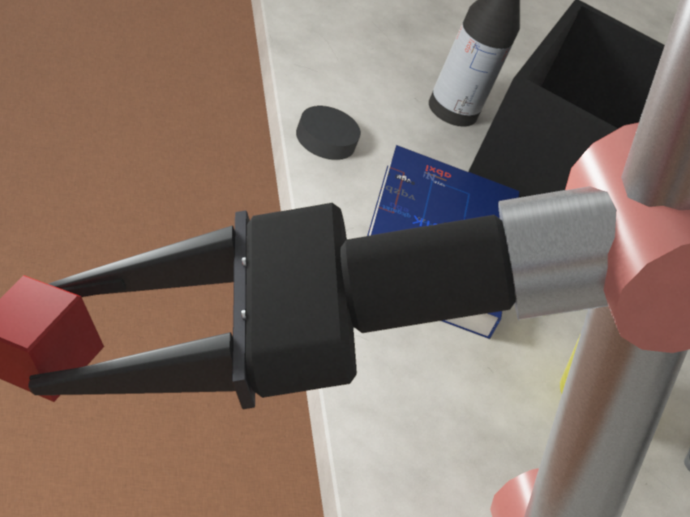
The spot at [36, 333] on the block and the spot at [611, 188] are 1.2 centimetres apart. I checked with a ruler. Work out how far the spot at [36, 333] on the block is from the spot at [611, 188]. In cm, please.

1.2 centimetres can't be right. It looks like about 25.9 centimetres.

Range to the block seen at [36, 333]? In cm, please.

approx. 57.2 centimetres

